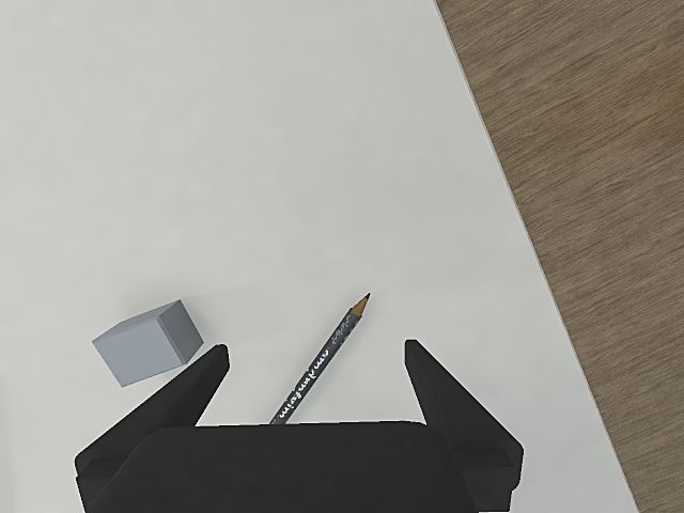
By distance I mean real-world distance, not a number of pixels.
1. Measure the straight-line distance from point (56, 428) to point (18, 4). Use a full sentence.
Measured point to point, point (56, 428) and point (18, 4) are 22cm apart.
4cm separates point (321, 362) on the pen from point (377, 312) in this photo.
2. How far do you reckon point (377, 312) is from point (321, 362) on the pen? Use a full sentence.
The segment joining point (321, 362) on the pen and point (377, 312) has a length of 4cm.
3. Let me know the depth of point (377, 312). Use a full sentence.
The camera is separated from point (377, 312) by 16cm.
